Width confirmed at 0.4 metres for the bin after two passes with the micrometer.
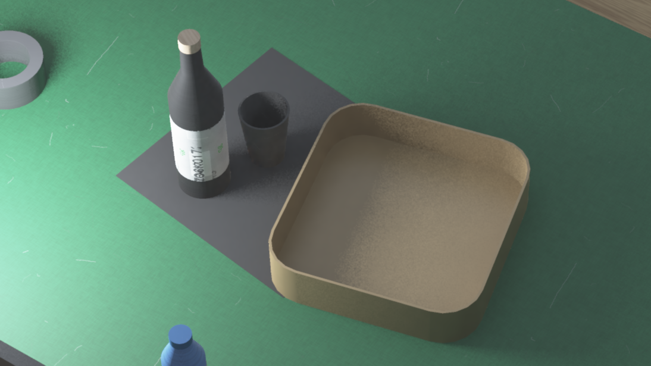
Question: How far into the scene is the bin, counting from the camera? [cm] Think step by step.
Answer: Physical size ≈ 40.0 cm (given)
Opposite edges: (291, 189), (508, 252)
Apparent size = √((508 - 291)² + (252 - 189)²) = 226 px
Focal length ≈ 2280 px
Depth = focal length × physical size / apparent size = 2280 × 40.0 / 226 = 403.5 cm
